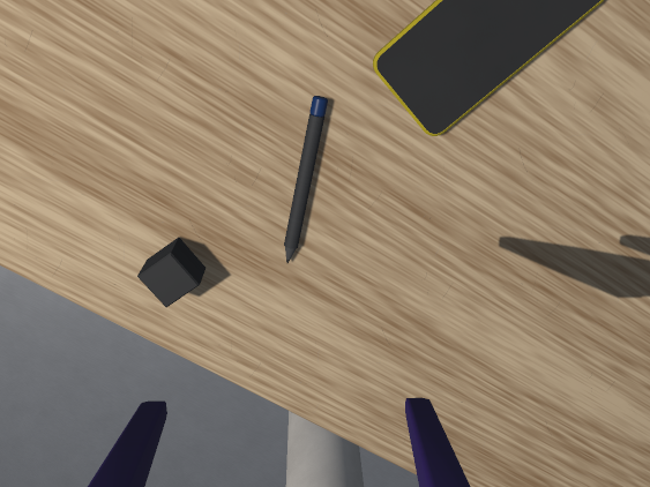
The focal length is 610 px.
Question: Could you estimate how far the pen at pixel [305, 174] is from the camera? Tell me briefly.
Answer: Maybe 16.2 inches.

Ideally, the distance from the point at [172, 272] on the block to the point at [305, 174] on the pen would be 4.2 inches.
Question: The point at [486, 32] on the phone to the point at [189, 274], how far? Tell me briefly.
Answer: Looks like 9.9 inches.

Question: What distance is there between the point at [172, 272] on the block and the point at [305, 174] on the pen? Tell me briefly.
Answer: About 4.4 inches.

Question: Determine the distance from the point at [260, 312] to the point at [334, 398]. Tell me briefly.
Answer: Around 3.9 inches, point to point.

